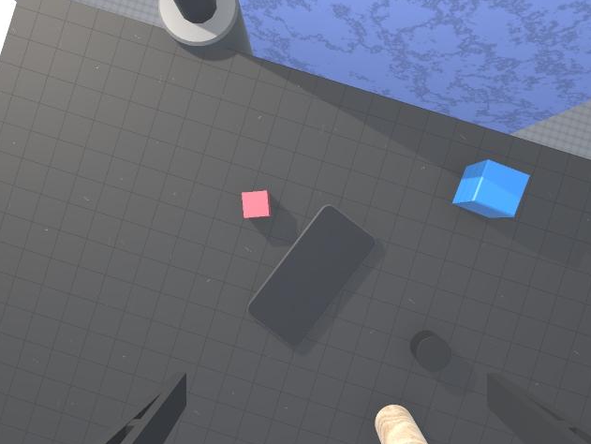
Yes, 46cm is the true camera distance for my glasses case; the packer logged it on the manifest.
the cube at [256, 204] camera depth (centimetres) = 34.6
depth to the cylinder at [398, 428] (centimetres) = 32.9
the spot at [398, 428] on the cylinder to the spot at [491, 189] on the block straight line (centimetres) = 26.1
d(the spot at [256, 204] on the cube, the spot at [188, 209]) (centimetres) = 8.7
